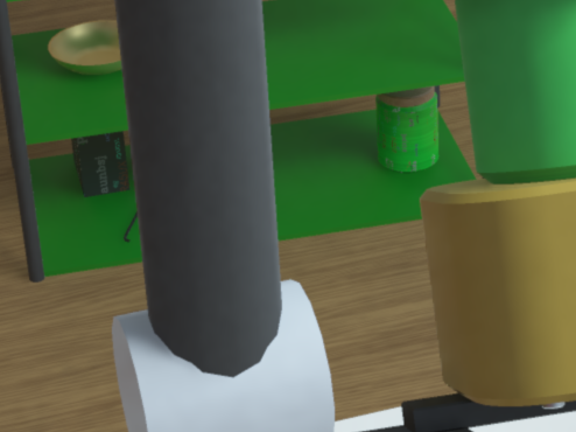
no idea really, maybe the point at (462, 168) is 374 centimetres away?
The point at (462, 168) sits 272 centimetres from the camera.
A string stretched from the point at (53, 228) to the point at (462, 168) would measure 55 centimetres.
